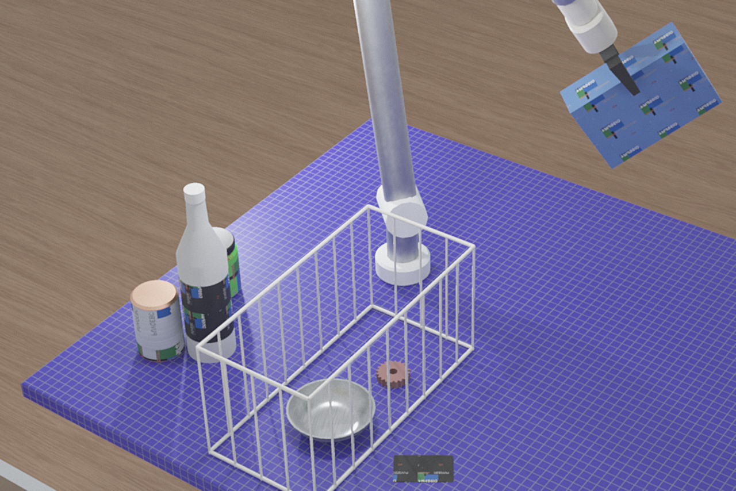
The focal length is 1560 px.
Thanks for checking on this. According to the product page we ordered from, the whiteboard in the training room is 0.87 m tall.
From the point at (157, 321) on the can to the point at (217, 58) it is 2.5 m.
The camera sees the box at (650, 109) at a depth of 2.49 m.
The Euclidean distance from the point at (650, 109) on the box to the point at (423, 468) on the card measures 0.7 m.
